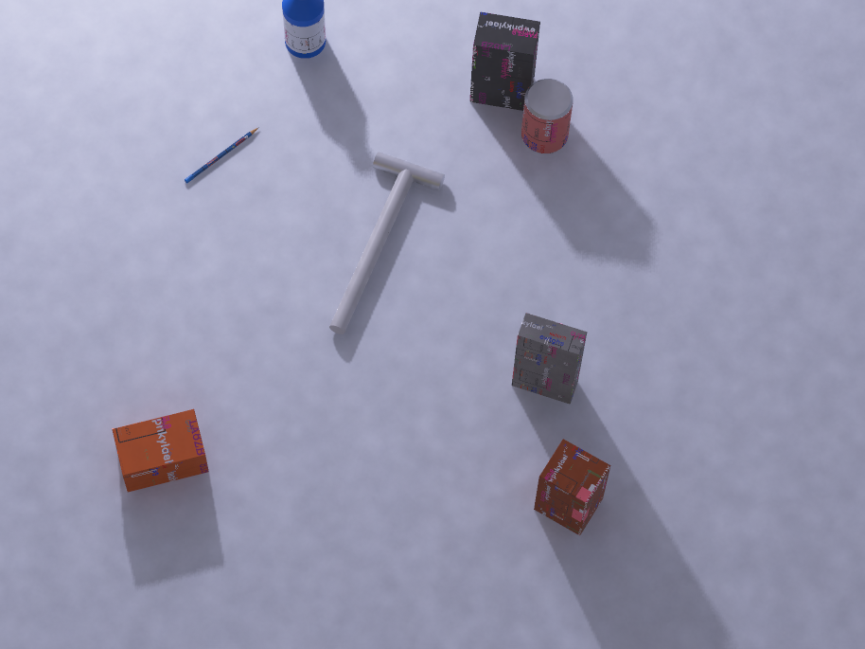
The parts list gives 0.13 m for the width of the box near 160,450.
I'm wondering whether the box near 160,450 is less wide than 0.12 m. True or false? false
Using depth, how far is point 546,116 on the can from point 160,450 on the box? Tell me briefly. Going straight from point 546,116 on the can to point 160,450 on the box covers 0.86 m.
